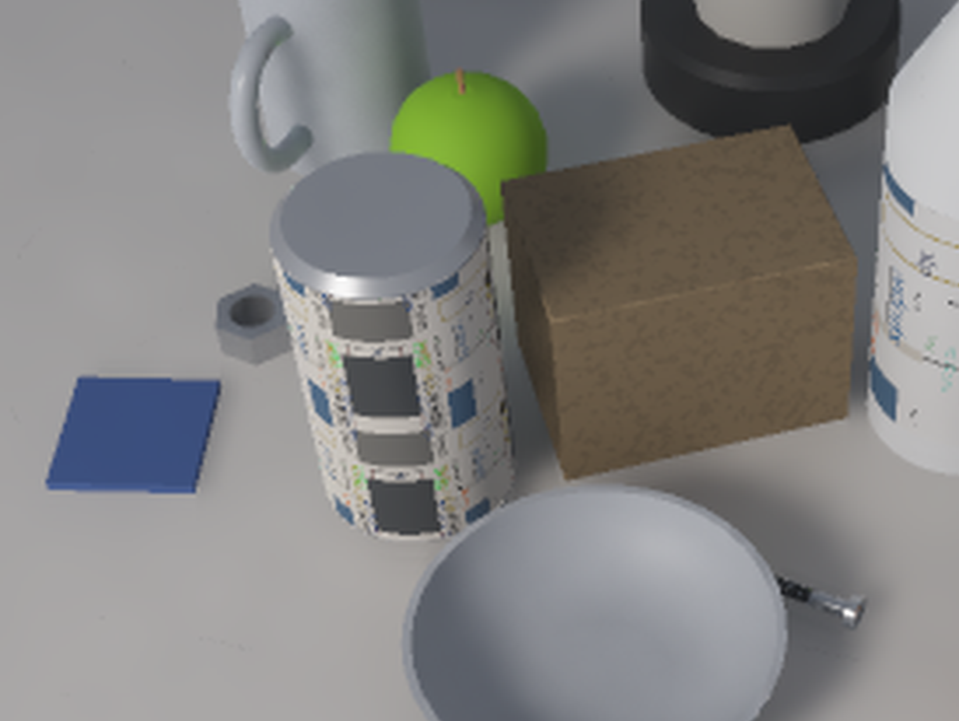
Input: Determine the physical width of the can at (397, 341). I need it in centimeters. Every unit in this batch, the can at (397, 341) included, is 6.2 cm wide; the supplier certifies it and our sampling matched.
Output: 6.2 cm
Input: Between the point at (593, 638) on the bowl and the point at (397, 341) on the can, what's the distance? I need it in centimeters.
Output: ~11.9 cm
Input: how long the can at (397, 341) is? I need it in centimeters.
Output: ~13.1 cm
